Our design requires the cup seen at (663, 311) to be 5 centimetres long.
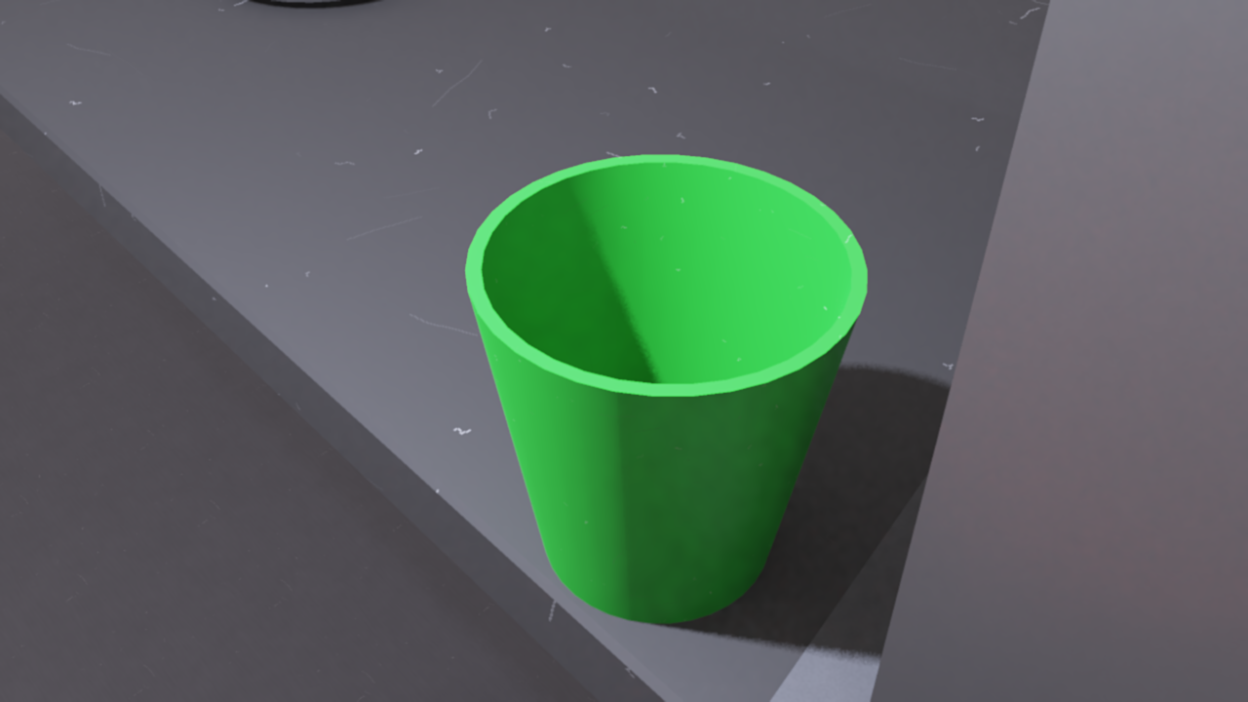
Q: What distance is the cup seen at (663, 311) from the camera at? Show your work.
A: Real size: about 10.2 cm
Endpoints: (554, 572), (710, 159)
Apparent size = sqrt((710 - 554)^2 + (572 - 159)^2) = 441 px
Focal length: about 1160 px
Depth = focal length * real size / apparent size = 1160 * 10.2 / 441 = 26.8 cm
